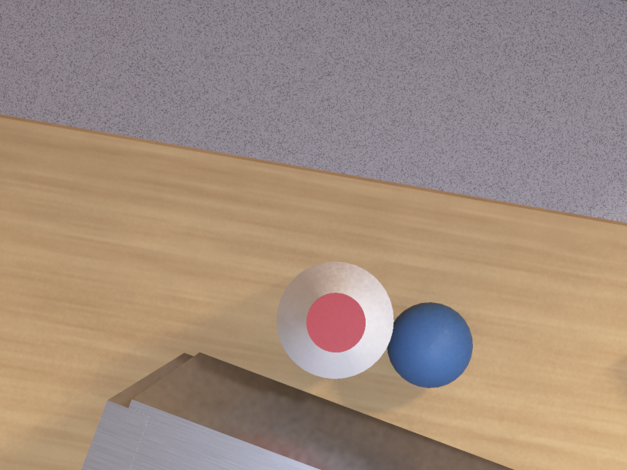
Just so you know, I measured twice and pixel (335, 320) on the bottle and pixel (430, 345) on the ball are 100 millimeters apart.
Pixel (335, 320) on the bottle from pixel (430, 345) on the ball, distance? 100 millimeters
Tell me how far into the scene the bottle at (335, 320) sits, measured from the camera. 721 millimeters
